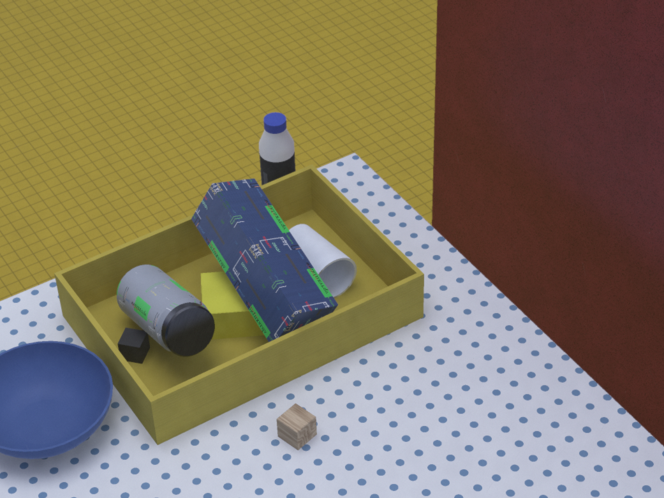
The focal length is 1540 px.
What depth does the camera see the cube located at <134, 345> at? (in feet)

Looks like 6.2 feet.

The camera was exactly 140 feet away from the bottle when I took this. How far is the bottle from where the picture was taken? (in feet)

That 140 feet doesn't fit this picture. I'd estimate 6.7 feet.

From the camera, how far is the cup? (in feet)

Roughly 6.3 feet.

